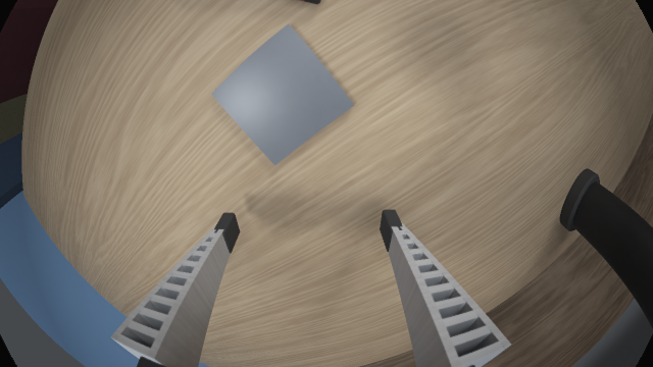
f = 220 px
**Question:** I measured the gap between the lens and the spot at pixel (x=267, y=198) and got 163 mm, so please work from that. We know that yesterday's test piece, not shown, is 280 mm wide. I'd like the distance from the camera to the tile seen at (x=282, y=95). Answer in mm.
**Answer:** 125

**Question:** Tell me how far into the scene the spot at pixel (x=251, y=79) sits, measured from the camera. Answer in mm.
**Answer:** 119

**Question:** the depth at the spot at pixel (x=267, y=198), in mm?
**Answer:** 163

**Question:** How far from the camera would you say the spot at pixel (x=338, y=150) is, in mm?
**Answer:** 148

